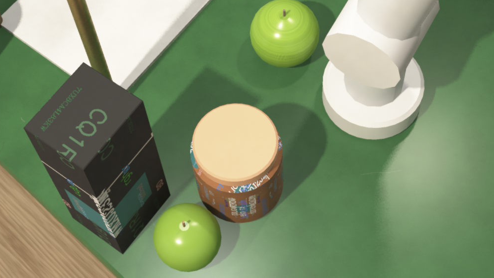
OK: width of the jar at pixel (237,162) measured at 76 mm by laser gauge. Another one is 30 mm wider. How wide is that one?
106 mm
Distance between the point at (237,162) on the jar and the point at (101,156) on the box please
133 mm
